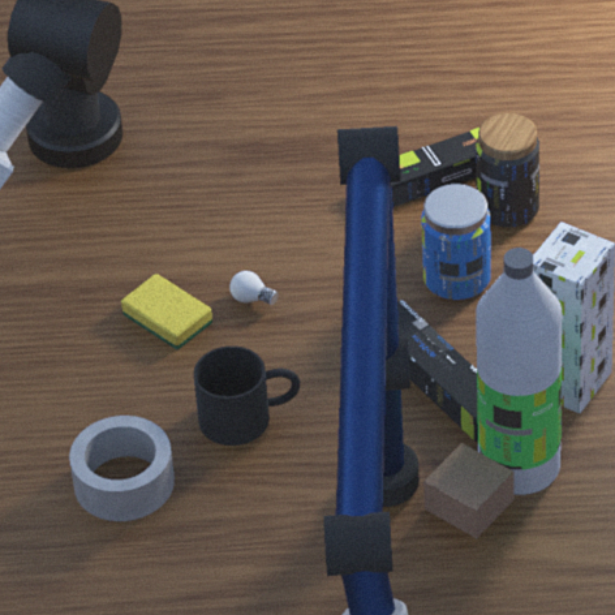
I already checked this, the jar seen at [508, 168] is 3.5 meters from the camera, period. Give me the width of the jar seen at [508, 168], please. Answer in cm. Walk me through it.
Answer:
Depth = 350.0 cm (as stated)
Endpoints: (477, 170), (538, 170)
Apparent size = 538 - 477 = 61 px
Focal length: about 3060 px
Actual size = depth * apparent size / focal length = 350.0 * 61 / 3060 = 7.0 cm
